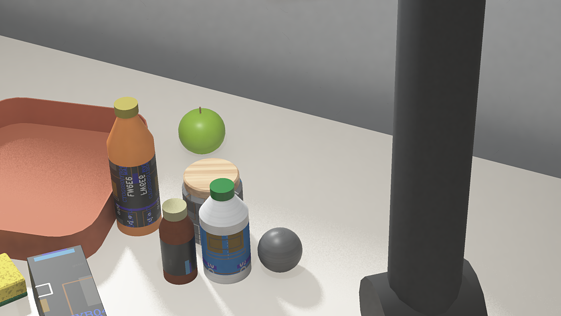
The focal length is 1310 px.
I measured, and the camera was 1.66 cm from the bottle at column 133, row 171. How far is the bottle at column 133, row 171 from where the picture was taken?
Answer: That 1.66 cm doesn't fit this picture. I'd estimate 1.66 metres.
